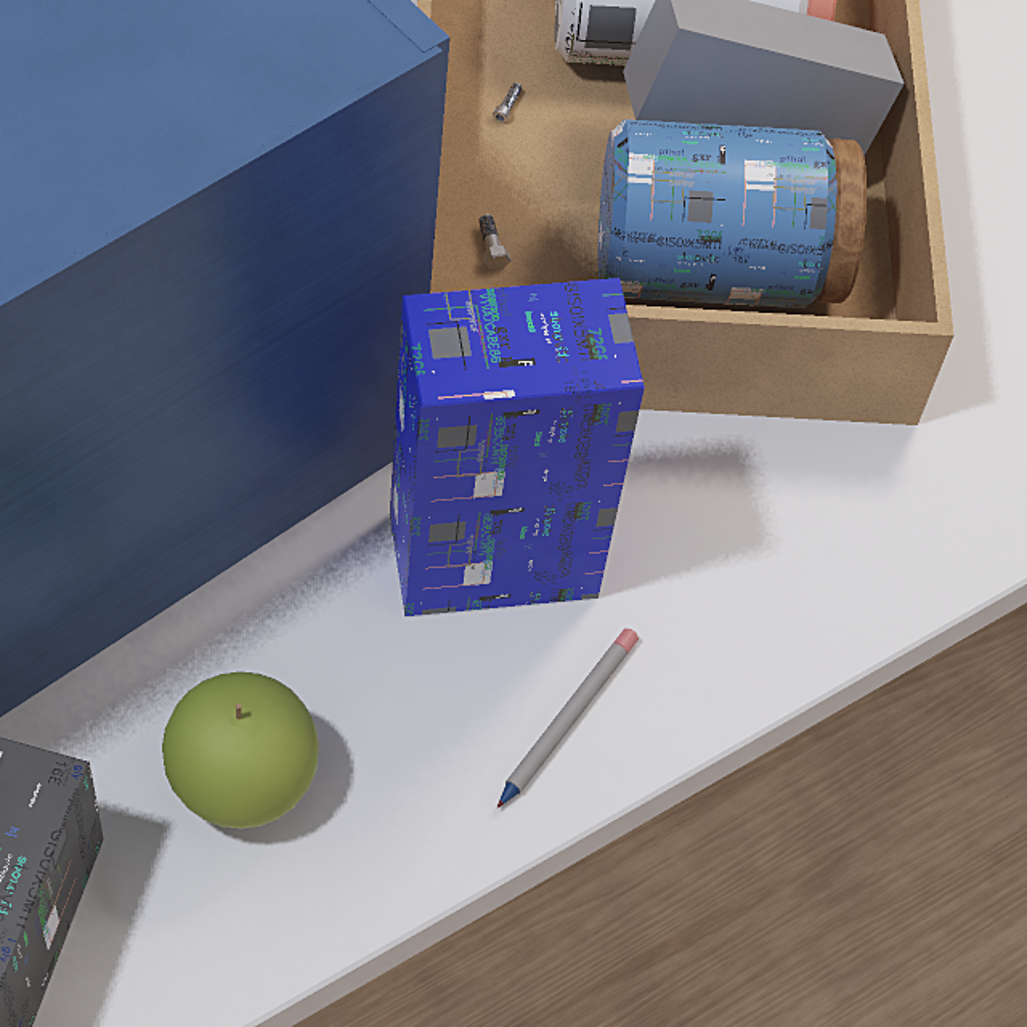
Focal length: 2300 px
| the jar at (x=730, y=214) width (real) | 0.086 meters |
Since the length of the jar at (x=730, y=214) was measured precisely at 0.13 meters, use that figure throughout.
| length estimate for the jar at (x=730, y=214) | 0.13 meters |
